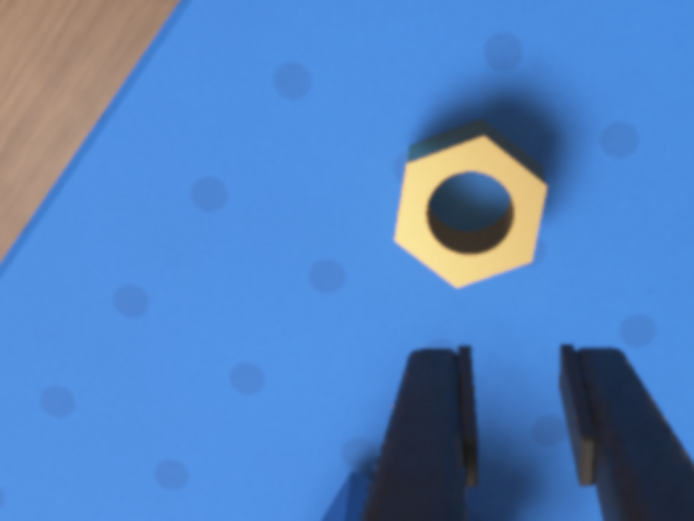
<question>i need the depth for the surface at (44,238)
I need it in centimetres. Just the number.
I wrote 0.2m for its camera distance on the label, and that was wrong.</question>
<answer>25</answer>
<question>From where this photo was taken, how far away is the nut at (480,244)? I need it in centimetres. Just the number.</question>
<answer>23.5</answer>
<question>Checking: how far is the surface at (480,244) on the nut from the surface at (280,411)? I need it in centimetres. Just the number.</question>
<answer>5.7</answer>
